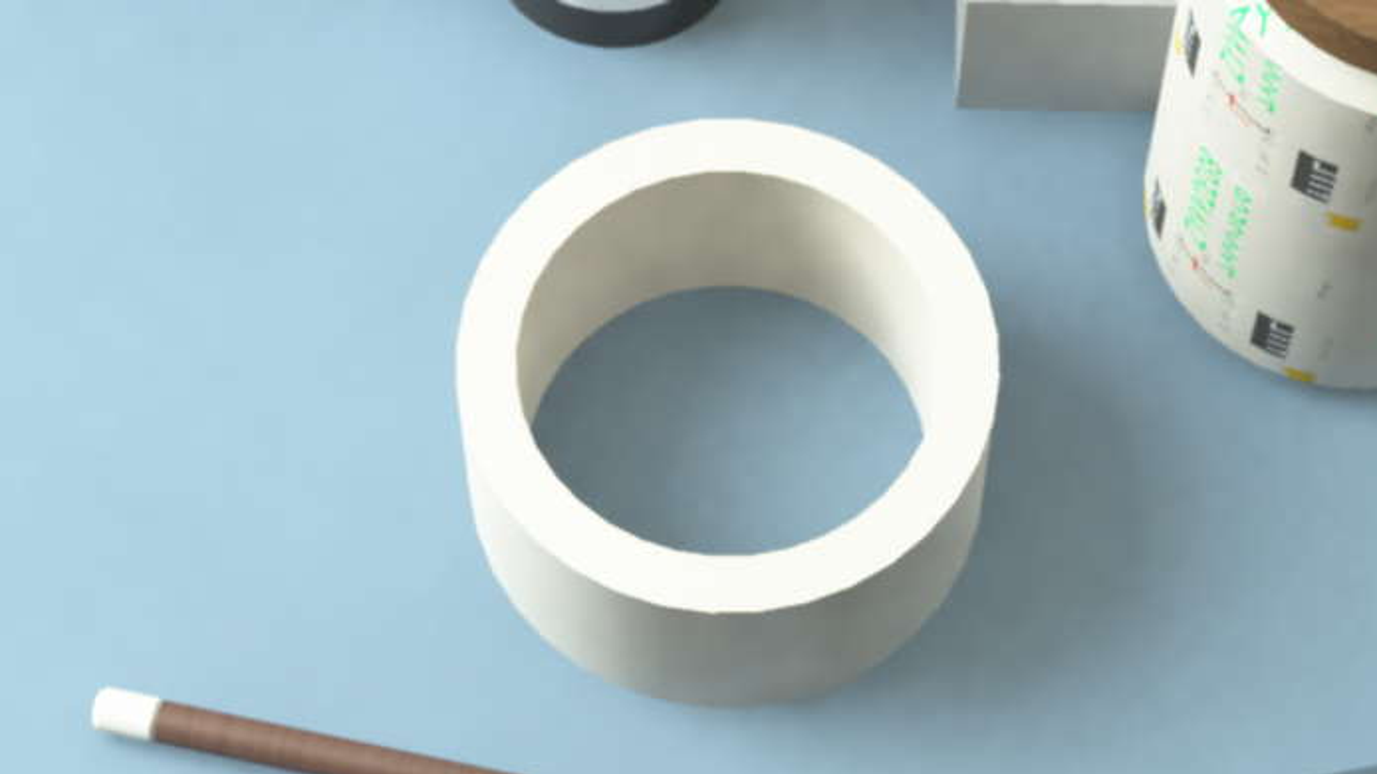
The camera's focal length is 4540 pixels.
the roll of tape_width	3.7 inches
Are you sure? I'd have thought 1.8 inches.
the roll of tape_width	3.7 inches
